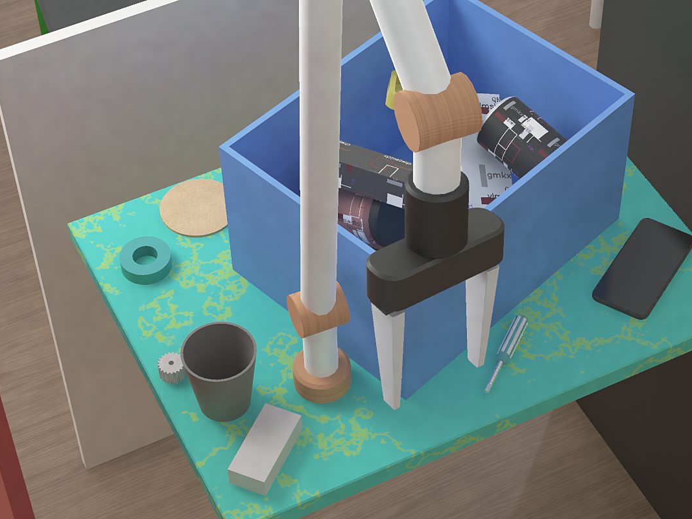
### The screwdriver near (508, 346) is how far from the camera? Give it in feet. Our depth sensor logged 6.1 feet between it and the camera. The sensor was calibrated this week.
6.1

